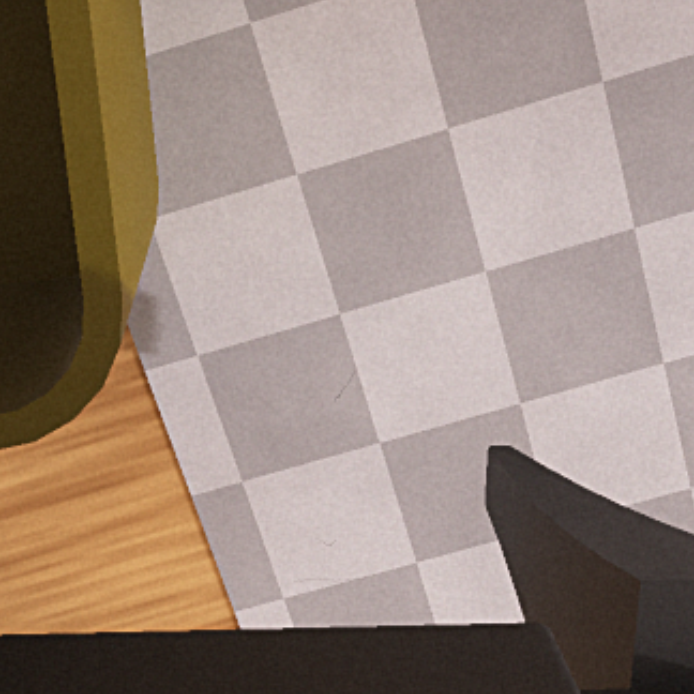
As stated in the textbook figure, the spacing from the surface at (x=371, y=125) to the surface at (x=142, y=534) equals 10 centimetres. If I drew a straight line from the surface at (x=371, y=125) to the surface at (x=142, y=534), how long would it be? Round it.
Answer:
10 centimetres.
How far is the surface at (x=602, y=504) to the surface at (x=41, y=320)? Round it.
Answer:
10 centimetres.
